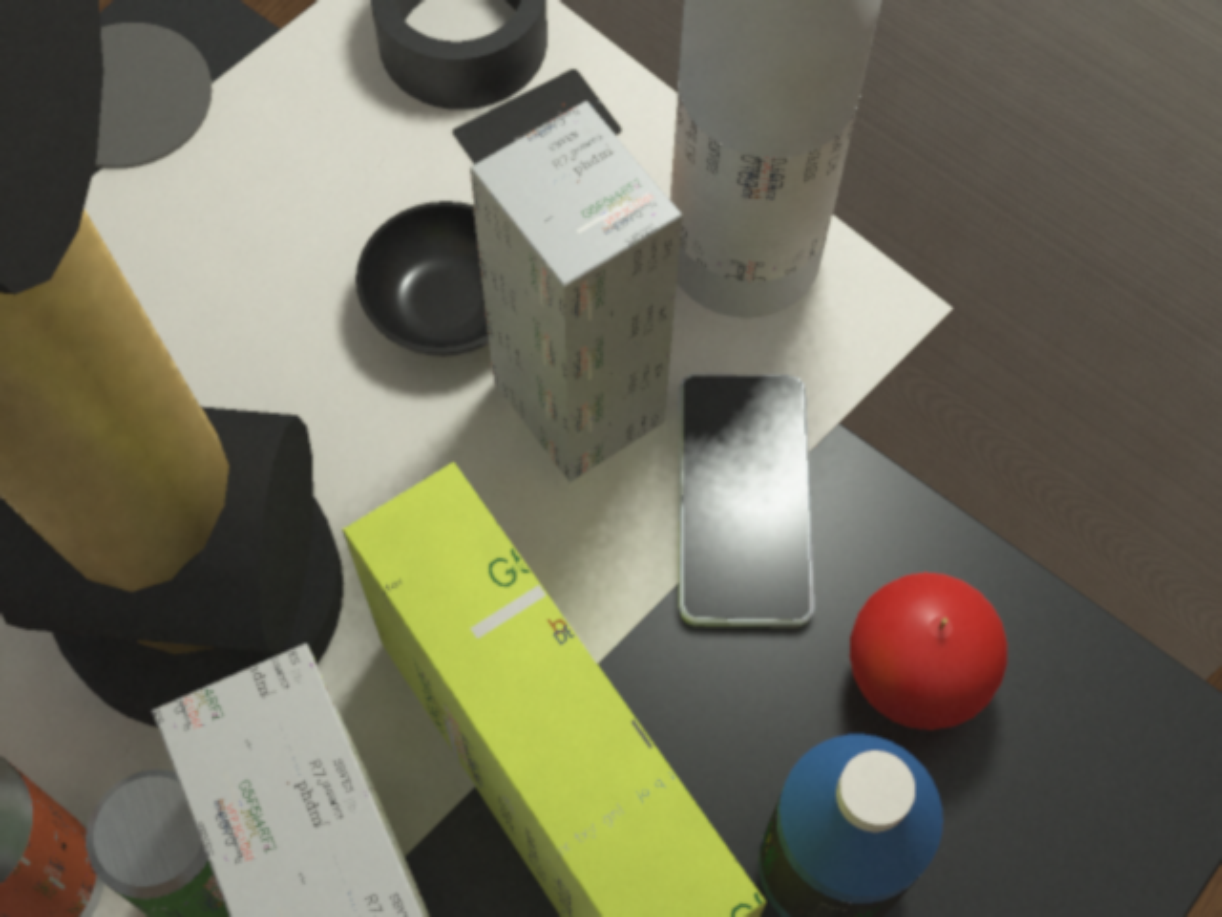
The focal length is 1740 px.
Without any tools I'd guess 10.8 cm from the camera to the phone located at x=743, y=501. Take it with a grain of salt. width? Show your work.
Depth ≈ 91.0 cm
Endpoints: (678, 500), (808, 498)
Size in the image = √((808 - 678)² + (500 - 498)²) = 130 px
Real size = depth × size in the image / focal length = 91.0 × 130 / 1740 = 6.8 cm
